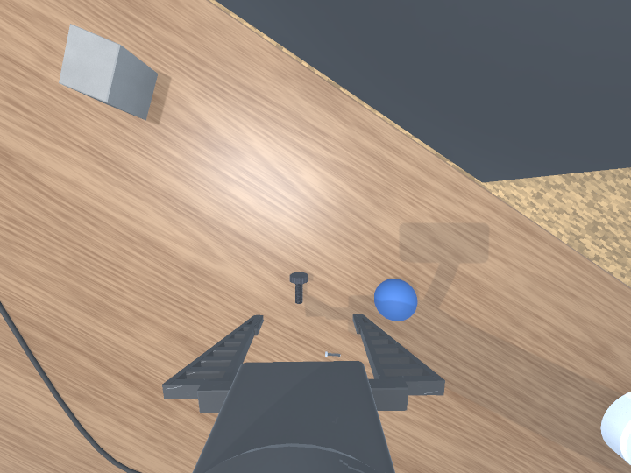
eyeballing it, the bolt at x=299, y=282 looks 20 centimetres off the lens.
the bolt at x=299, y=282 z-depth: 22 centimetres
